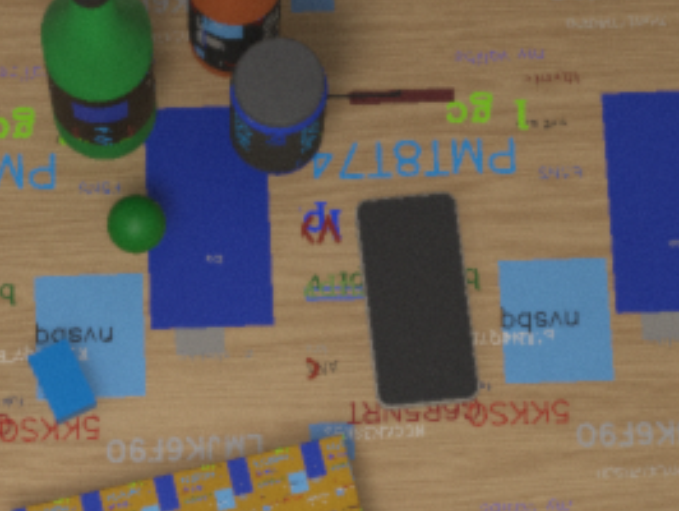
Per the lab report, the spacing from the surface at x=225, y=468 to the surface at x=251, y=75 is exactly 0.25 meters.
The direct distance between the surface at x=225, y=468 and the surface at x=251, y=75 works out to 0.25 meters.
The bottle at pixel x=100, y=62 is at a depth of 2.05 meters.
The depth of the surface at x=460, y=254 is 2.22 meters.
